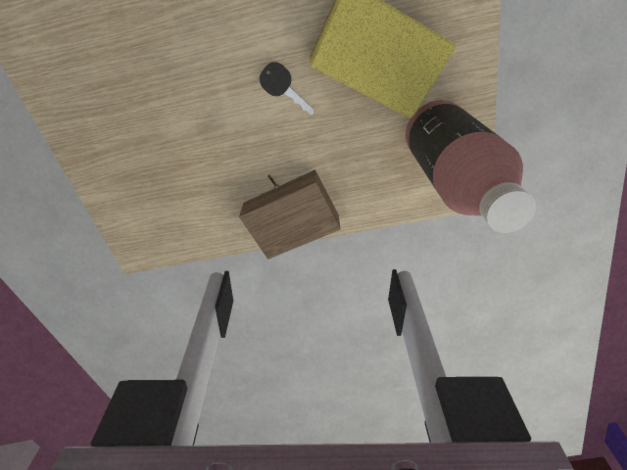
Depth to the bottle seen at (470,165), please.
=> The camera is 26.6 cm from the bottle seen at (470,165).
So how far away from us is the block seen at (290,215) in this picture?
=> Estimated at 39.9 cm.
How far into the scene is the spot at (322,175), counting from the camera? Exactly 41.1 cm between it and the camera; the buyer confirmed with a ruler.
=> From what you told me, 41.1 cm.
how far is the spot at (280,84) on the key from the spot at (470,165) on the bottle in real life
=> Straight line: 19 cm.
